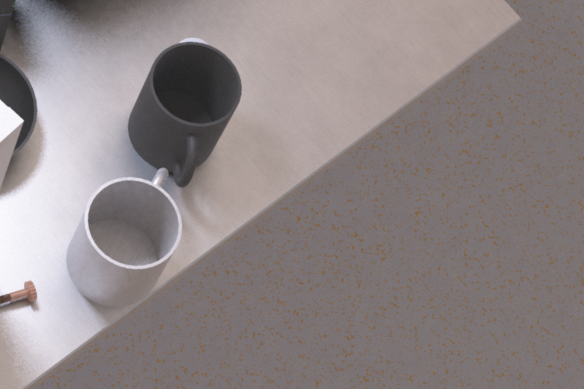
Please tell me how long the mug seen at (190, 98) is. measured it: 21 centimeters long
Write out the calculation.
True span ~ 21.0 cm, as given
Answer: 21.0 cm
